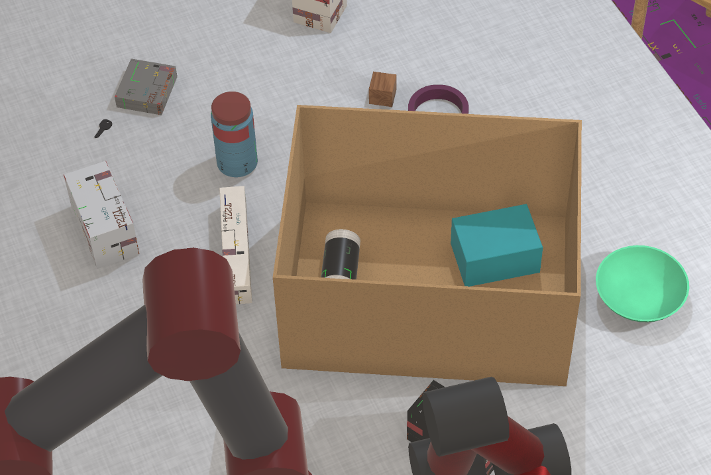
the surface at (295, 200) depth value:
2.4 m
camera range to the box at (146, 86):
2.7 m
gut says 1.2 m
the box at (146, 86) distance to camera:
2.7 m
